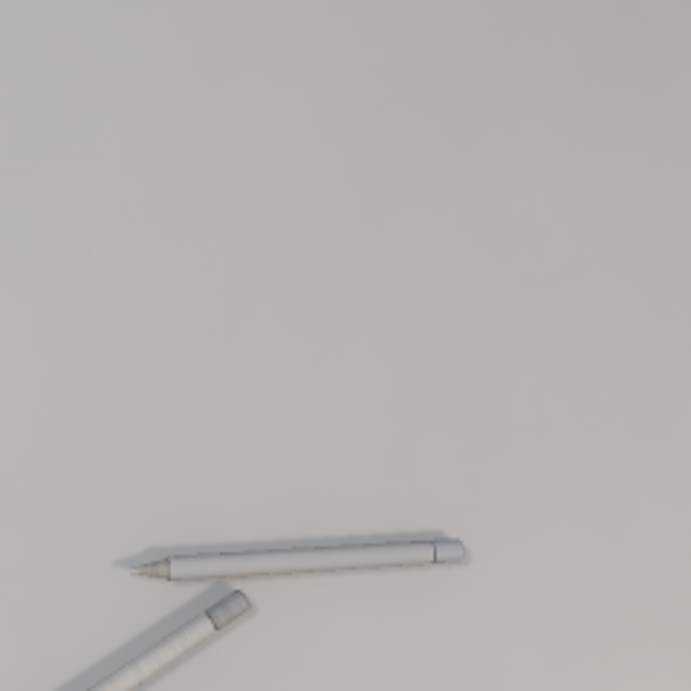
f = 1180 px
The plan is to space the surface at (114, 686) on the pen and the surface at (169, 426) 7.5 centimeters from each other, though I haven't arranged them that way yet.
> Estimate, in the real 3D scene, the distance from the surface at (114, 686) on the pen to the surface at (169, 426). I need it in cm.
~7.9 centimeters.
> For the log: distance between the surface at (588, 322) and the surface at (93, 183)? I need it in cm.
~17.4 centimeters.
